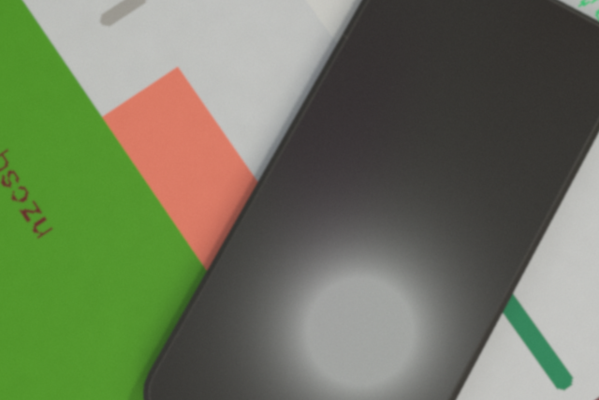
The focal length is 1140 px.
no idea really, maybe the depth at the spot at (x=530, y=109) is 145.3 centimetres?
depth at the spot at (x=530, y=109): 28.8 centimetres
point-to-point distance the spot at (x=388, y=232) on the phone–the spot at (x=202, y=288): 4.8 centimetres
